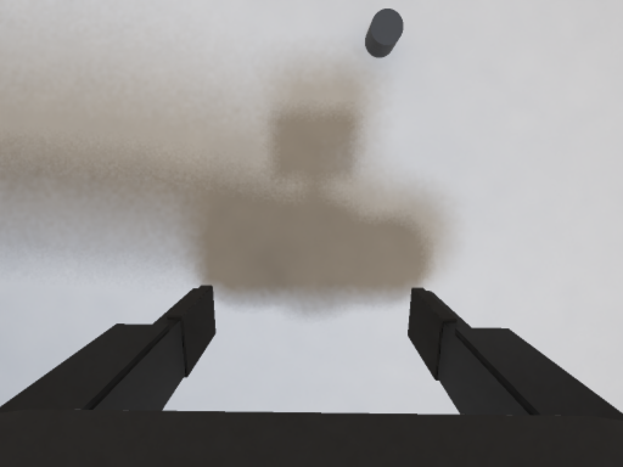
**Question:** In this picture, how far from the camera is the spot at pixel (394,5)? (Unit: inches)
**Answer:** 5.9

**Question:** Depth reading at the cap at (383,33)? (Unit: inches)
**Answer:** 5.5

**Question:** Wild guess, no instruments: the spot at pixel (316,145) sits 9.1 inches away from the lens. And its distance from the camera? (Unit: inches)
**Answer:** 6.3

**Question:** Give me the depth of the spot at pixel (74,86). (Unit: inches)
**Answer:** 6

